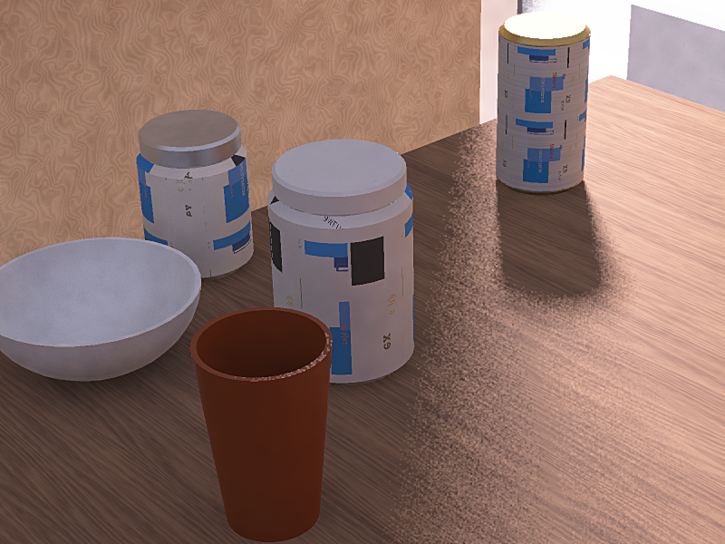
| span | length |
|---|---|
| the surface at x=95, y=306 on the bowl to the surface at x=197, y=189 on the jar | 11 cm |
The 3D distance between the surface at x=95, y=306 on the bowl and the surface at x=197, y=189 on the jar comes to 11 cm.
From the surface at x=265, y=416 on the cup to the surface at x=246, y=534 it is 9 cm.
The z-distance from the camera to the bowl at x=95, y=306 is 104 cm.
